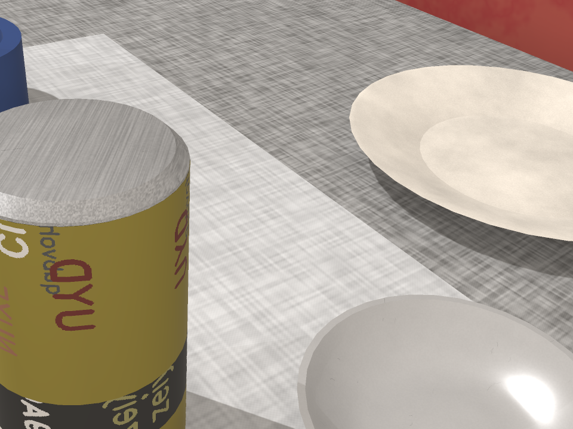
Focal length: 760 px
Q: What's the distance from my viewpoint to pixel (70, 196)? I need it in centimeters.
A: 19.2
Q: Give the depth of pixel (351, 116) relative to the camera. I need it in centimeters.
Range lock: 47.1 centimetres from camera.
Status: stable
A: 47.1
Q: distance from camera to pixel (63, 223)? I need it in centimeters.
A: 18.9
